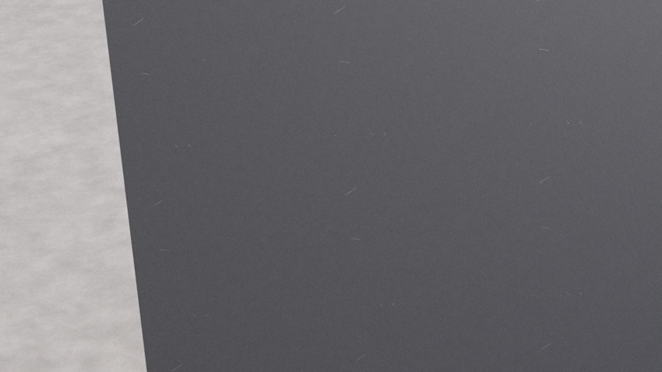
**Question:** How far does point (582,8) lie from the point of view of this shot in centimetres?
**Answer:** 71 centimeters

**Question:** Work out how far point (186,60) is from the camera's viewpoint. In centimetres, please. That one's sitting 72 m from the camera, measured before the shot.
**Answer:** That 72 m doesn't fit this picture. I'd estimate 71.7 centimeters.

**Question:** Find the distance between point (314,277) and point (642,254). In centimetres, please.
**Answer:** 13.6 centimeters

